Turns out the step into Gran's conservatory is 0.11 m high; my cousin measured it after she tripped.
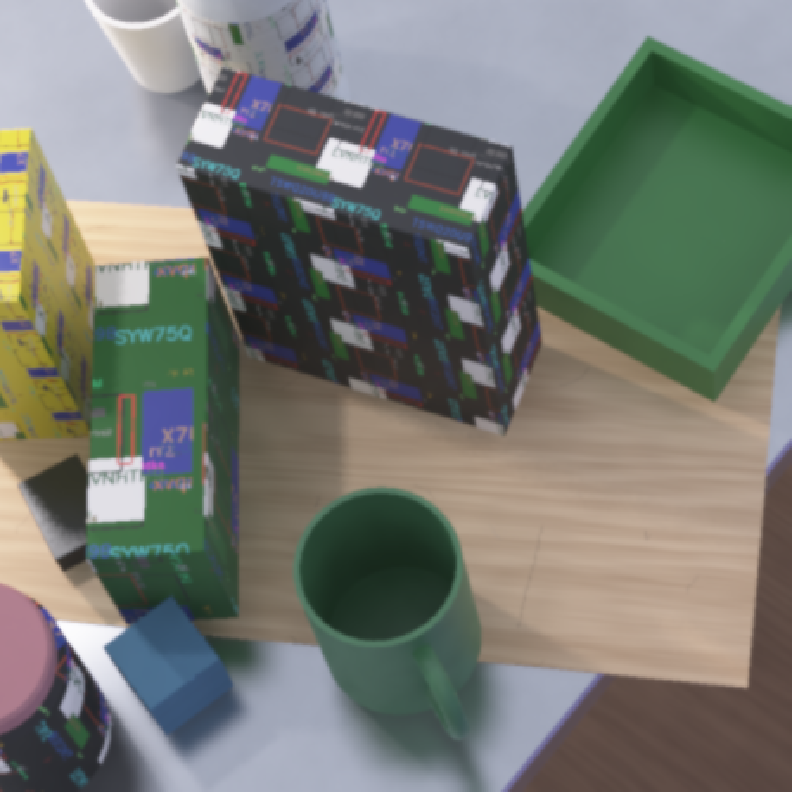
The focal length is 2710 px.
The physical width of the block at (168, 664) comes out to 0.04 m.
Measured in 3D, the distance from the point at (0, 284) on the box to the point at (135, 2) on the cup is 0.28 m.
